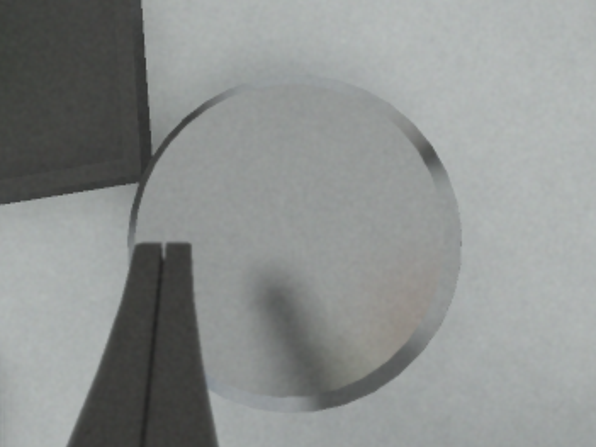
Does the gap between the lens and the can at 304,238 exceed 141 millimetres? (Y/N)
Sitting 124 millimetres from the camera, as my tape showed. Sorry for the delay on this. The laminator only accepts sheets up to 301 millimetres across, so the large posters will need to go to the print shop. N
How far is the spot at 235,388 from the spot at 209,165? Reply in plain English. Straight-line distance, the spot at 235,388 to the spot at 209,165: 44 millimetres.
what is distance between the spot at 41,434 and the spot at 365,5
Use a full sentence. The direct distance between the spot at 41,434 and the spot at 365,5 works out to 135 millimetres.
